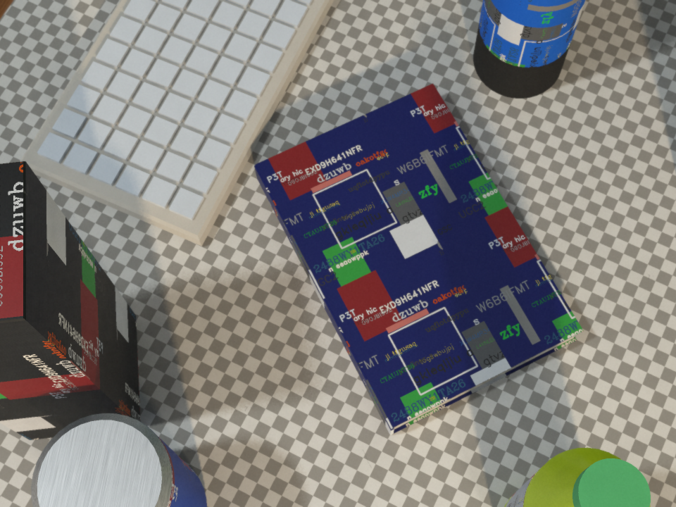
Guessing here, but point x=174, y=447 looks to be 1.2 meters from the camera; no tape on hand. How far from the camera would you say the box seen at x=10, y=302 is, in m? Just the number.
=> 0.407
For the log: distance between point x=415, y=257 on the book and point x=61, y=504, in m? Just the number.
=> 0.254
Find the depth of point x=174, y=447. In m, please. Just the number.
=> 0.607
